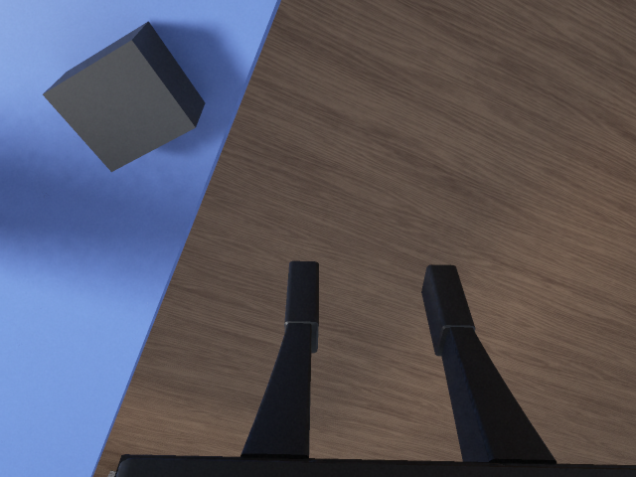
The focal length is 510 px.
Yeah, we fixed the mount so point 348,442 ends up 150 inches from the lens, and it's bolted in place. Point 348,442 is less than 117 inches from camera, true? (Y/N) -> N
